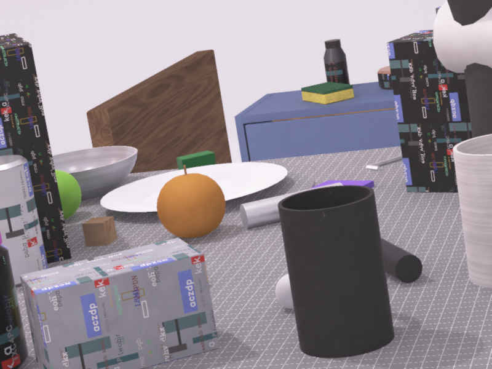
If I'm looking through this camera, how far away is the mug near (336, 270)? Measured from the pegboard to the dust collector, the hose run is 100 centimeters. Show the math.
Physical size ≈ 13.4 cm
Edge pixels: (324, 187), (348, 356)
Apparent size = √((348 - 324)² + (356 - 187)²) = 171 px
Focal length ≈ 1430 px
Depth = focal length · physical size / apparent size = 1430 · 13.4 / 171 = 112.1 cm
